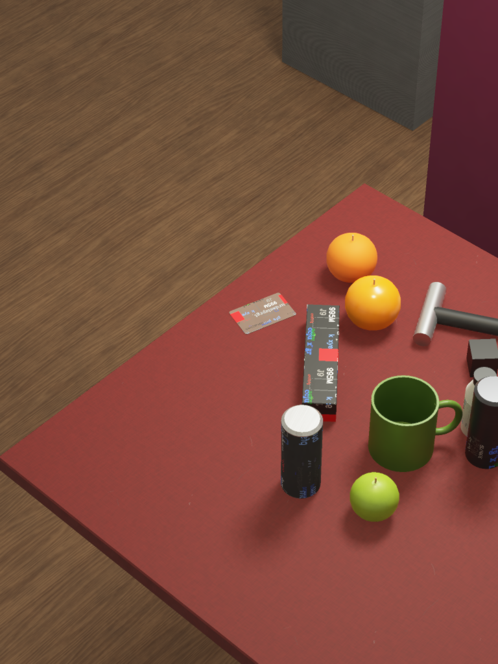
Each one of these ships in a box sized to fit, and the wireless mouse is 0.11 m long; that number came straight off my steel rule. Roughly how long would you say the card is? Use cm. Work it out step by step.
Depth ≈ 221.6 cm
Opposite edges: (237, 323), (287, 303)
Size in the image = √((287 - 237)² + (323 - 303)²) = 54 px
Focal length ≈ 1490 px
True size = depth · size in the image / focal length = 221.6 · 54 / 1490 = 8.0 cm
